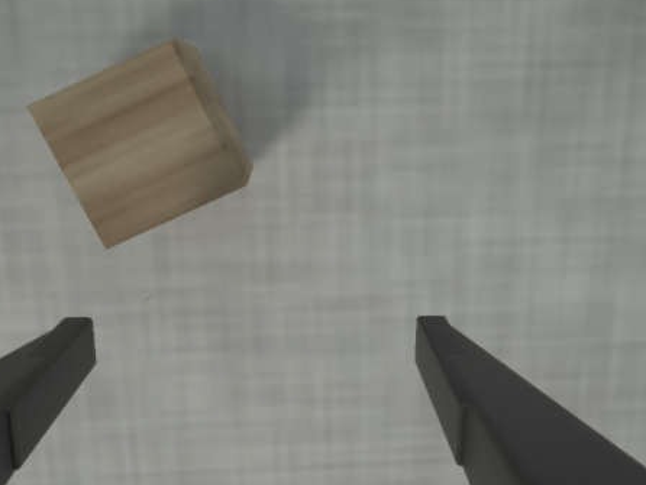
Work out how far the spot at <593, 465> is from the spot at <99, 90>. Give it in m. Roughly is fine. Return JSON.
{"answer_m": 0.14}
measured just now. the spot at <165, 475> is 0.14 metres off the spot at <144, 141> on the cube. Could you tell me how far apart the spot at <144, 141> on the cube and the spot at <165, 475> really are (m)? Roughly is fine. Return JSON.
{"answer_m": 0.14}
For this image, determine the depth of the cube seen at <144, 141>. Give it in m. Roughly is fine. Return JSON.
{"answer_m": 0.15}
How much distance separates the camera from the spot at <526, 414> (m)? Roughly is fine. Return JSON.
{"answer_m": 0.09}
